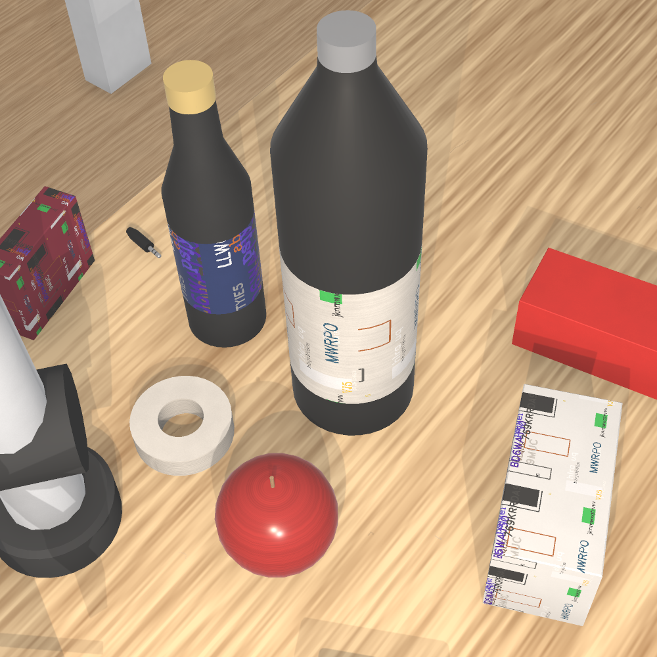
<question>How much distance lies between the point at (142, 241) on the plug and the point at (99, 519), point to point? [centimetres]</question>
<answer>26.3 cm.</answer>
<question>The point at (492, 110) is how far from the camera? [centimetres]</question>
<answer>96.7 cm.</answer>
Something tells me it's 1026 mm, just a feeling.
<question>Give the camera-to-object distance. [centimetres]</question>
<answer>96.7 cm.</answer>
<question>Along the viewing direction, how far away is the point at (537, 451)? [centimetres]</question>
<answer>66.6 cm.</answer>
